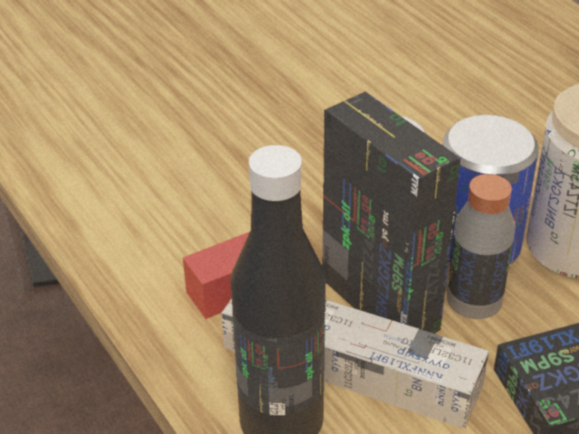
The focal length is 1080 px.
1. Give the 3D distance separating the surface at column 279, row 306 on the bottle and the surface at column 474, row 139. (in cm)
25.9
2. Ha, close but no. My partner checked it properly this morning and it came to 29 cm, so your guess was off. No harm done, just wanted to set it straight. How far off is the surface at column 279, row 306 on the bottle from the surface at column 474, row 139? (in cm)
29
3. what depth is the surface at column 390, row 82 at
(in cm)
122.4
